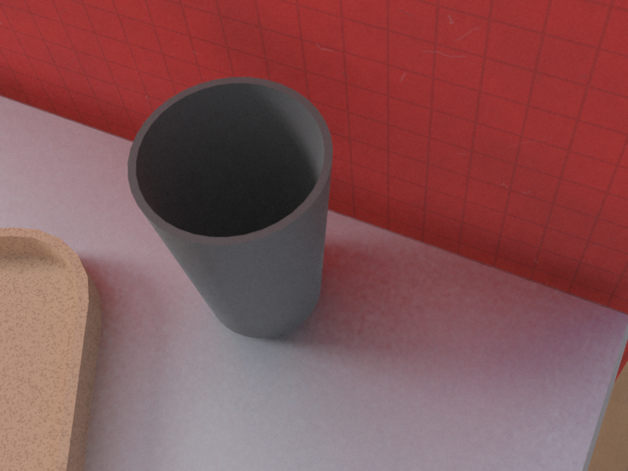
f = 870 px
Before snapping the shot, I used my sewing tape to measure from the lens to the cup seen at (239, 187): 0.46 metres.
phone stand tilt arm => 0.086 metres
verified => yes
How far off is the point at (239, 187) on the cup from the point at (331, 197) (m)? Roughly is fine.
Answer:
The straight-line distance between the point at (239, 187) on the cup and the point at (331, 197) is 0.09 metres.
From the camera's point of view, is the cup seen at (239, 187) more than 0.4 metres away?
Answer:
Yes.
